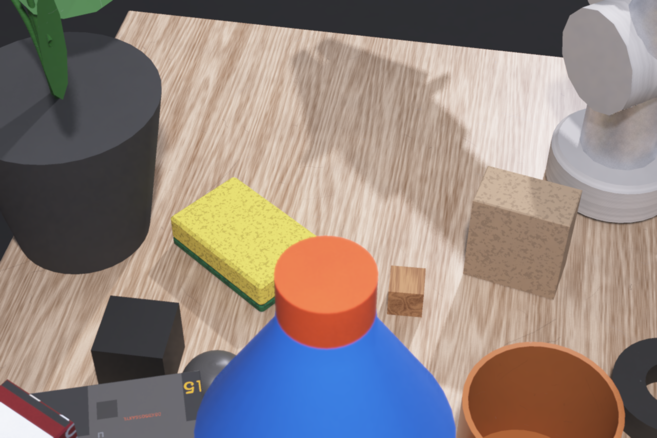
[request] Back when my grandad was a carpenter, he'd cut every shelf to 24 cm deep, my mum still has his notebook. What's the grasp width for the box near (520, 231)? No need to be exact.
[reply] Roughly 6 cm.
